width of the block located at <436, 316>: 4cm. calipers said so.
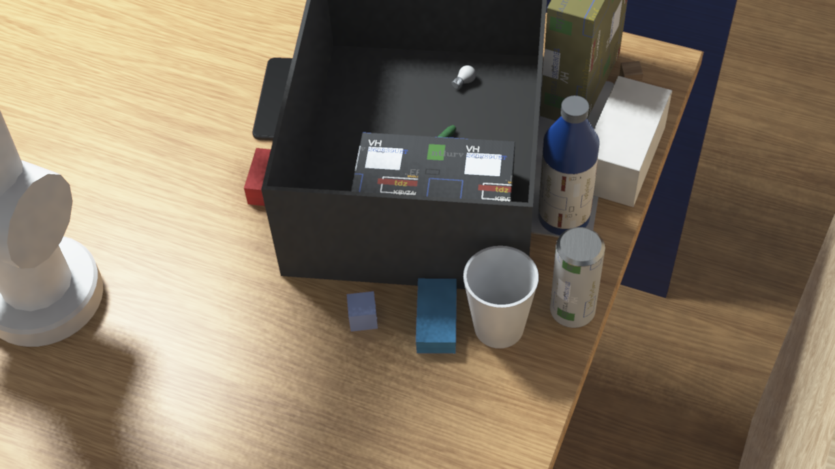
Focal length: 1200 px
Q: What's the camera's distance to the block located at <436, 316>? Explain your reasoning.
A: True size = 4.0 cm, as given
Endpoints: (416, 315), (455, 316)
Apparent size = √((455 - 416)² + (316 - 315)²) = 39 px
Depth = focal length × true size / apparent size = 1200 × 4.0 / 39 = 123.1 cm
